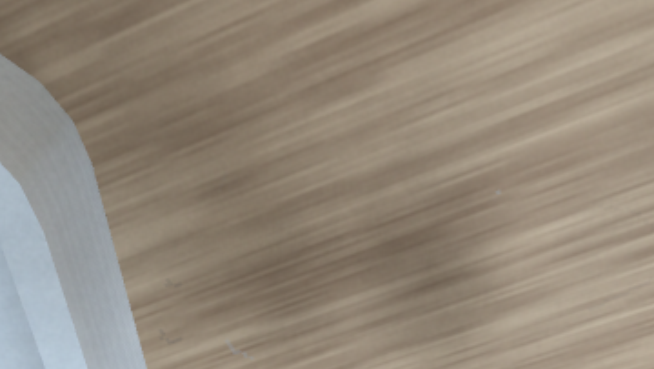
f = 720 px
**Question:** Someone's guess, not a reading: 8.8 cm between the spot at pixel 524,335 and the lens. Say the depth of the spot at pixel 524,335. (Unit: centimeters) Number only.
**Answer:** 11.5

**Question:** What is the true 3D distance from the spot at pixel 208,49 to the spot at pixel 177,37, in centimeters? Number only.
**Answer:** 0.4

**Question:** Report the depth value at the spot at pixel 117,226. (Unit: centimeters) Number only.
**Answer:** 10.8

